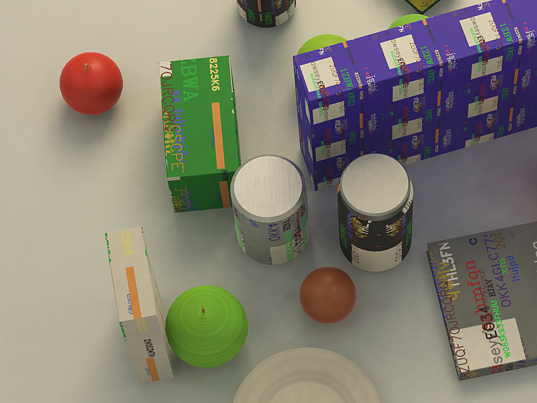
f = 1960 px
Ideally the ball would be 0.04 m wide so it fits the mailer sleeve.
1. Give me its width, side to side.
My estimate is 0.06 m.
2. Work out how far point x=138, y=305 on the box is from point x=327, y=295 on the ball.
Looks like 0.21 m.
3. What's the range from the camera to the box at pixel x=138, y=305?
1.79 m from the camera.
